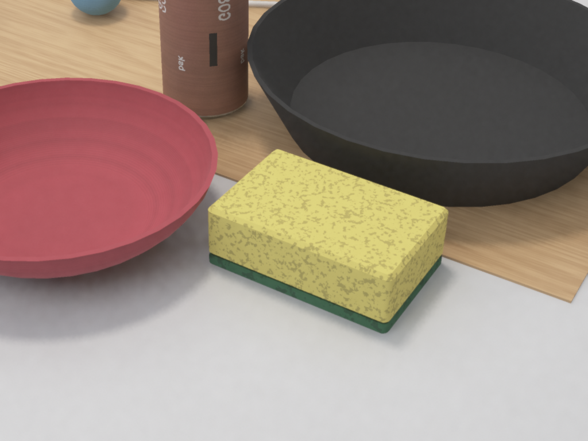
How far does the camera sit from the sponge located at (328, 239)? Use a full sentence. The distance between the lens and the sponge located at (328, 239) is 500 mm.
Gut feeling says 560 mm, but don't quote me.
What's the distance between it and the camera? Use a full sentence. Seen from the camera, the sponge located at (328, 239) lies at a depth of 500 mm.
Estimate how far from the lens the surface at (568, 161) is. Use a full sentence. The range from the camera to the surface at (568, 161) is 555 mm.
